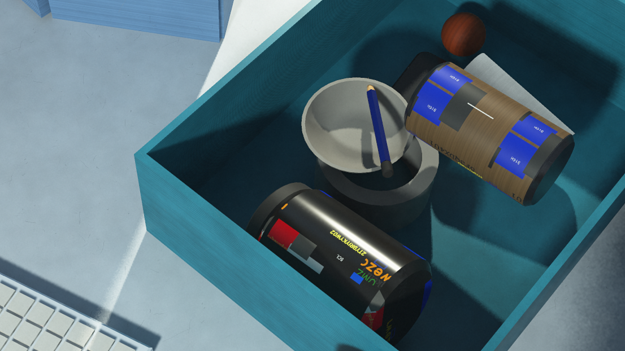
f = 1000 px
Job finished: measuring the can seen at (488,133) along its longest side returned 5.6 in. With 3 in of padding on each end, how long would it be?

11.6 in

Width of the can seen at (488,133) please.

~2.8 in

